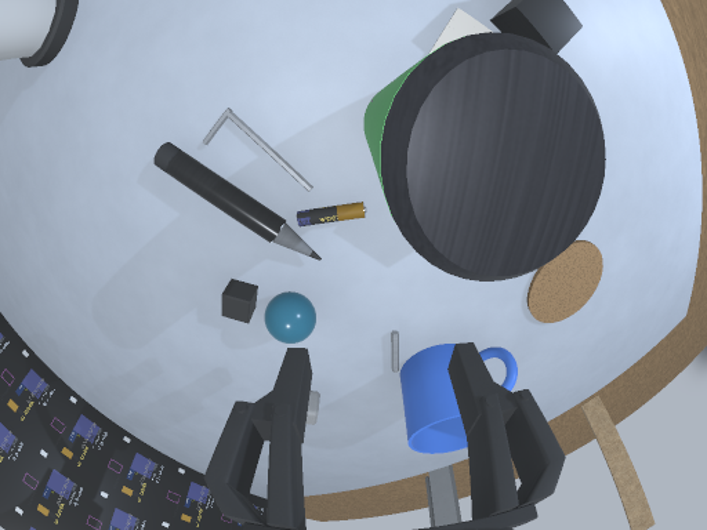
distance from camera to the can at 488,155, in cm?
4.3
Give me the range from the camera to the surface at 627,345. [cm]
27.8
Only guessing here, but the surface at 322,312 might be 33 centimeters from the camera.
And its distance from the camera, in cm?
23.4
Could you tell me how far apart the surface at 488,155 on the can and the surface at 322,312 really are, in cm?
20.6
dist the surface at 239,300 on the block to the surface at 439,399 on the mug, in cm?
17.4
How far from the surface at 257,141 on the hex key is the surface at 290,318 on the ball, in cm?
11.9
